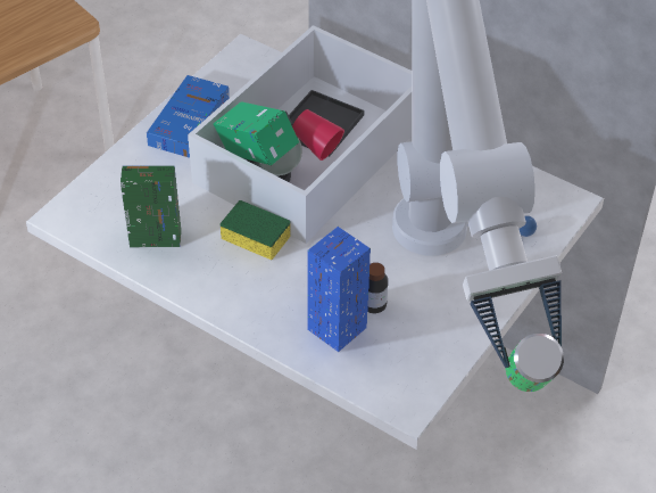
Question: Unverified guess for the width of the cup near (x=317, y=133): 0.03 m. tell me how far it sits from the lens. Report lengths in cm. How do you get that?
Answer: Real span ≈ 5.9 cm
Edges: (304, 144), (328, 121)
Apparent span = √((328 - 304)² + (144 - 121)²) = 33 px
Focal length ≈ 1380 px
Distance from the camera = focal length · real span / apparent span = 1380 · 5.9 / 33 = 246.7 cm
